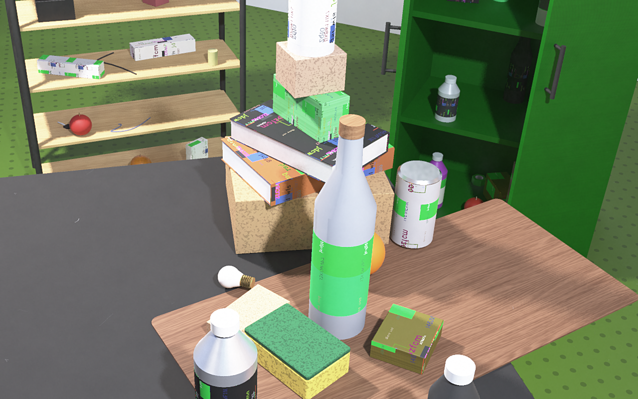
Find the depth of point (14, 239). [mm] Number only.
1210
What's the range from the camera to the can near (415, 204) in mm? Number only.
1184
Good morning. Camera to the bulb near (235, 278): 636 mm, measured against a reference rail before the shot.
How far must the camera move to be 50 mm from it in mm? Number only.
586
